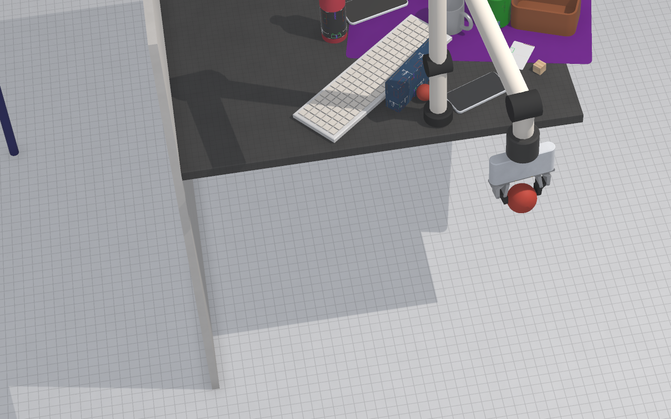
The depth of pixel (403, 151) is 5.14 m.
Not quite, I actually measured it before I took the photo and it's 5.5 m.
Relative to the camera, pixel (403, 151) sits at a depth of 5.5 m.
